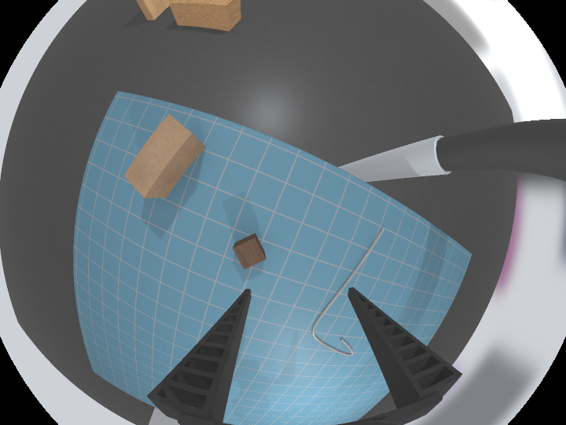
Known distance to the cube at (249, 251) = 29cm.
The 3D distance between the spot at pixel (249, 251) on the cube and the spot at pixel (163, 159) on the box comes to 19cm.
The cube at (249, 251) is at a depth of 29cm.
